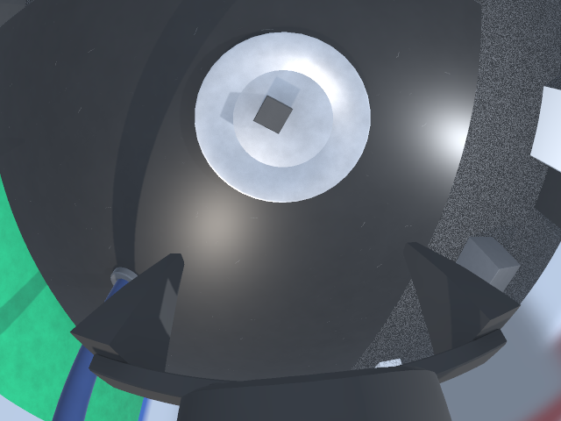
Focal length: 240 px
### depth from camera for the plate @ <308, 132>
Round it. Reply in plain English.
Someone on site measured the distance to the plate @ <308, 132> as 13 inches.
It's 13 inches.

